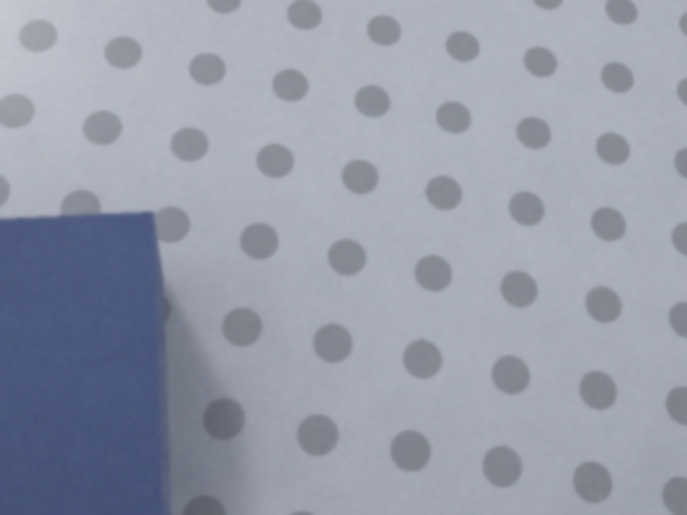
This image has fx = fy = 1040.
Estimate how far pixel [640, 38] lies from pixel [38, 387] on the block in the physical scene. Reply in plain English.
roughly 5.5 inches
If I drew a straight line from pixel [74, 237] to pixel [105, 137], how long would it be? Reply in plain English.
Around 1.8 inches, point to point.
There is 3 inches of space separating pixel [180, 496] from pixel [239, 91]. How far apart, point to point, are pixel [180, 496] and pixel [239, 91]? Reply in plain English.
It comes to 3 inches.
